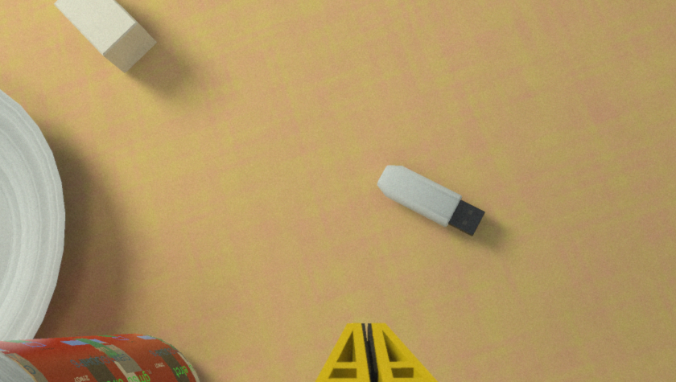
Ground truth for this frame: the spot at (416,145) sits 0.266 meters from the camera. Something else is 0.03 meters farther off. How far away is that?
0.296 meters
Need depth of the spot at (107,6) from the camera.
0.285 meters
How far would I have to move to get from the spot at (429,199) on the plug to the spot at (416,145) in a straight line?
0.03 meters
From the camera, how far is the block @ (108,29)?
0.281 meters
